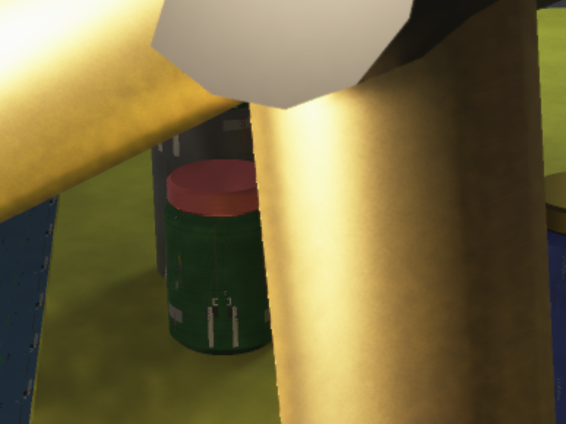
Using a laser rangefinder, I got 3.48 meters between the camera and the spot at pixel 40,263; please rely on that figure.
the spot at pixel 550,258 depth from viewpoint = 1.06 meters.
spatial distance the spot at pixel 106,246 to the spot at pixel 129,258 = 0.03 meters.
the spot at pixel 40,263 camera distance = 3.48 meters.
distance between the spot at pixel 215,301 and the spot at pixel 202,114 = 0.66 meters.
